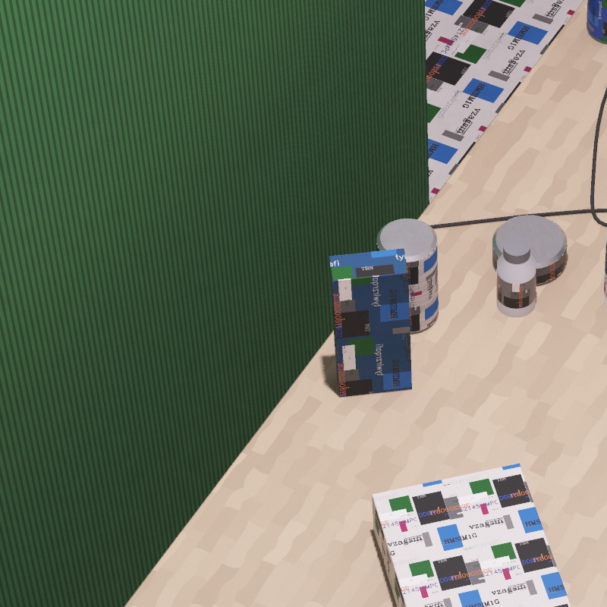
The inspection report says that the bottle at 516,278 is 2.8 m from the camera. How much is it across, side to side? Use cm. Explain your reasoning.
Depth: about 280.0 cm (as stated)
Endpoints: (496, 276), (535, 277)
Size in the image = sqrt((535 - 496)^2 + (277 - 276)^2) = 39 px
Focal length: about 2520 px
True size = depth * size in the image / focal length = 280.0 * 39 / 2520 = 4.3 cm
